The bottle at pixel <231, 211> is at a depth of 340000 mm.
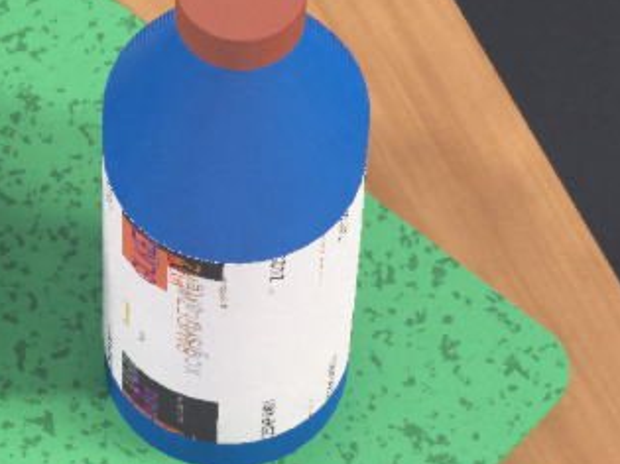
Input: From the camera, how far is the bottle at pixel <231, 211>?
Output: I think there's been a mix-up: it looks like 1118 mm, not 340000 mm.
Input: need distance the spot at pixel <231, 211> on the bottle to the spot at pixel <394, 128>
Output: Roughly 175 mm.
